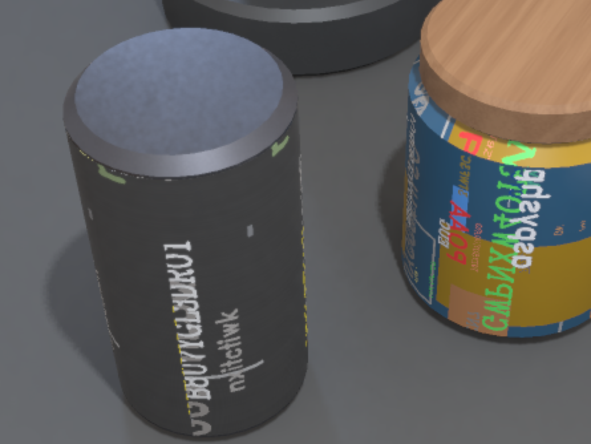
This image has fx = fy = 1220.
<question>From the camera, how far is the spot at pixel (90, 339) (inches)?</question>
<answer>Approximately 17.3 inches</answer>
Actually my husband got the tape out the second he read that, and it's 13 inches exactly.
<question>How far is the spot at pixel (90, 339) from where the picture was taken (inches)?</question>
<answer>13 inches</answer>
